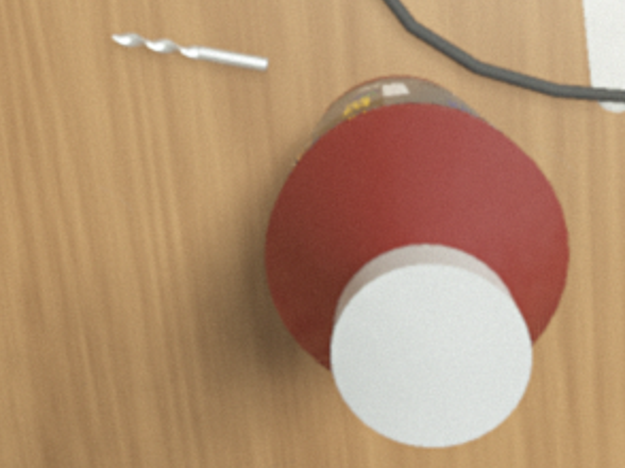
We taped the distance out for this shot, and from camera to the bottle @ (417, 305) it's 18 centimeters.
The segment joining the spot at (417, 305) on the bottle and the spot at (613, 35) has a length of 28 centimeters.
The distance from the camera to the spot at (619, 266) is 44 centimeters.
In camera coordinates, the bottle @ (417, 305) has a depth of 18 centimeters.
